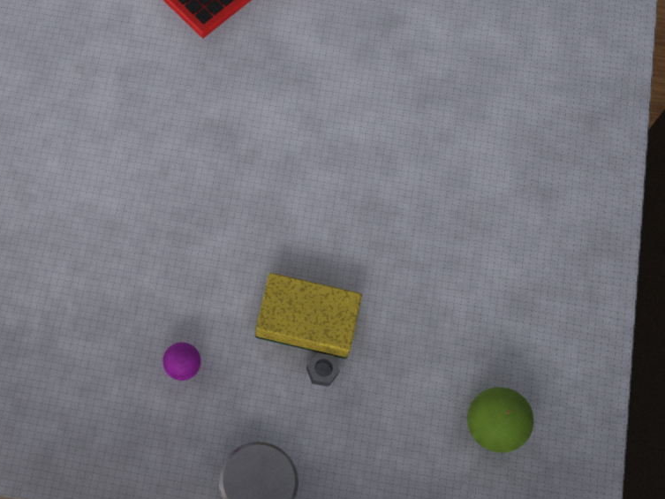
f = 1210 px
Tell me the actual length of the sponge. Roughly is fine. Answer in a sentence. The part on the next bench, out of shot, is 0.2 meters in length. The overall length of the sponge works out to 0.1 meters.
